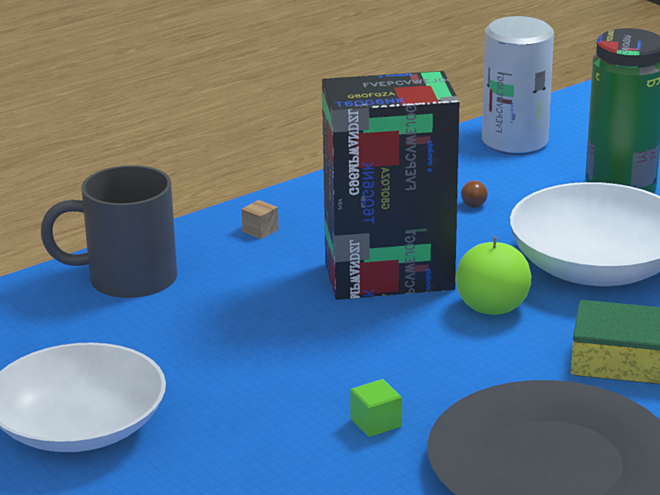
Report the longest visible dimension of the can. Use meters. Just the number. 0.13
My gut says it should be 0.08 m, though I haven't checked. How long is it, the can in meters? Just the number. 0.13
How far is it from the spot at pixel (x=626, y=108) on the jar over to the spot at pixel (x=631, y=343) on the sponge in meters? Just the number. 0.3
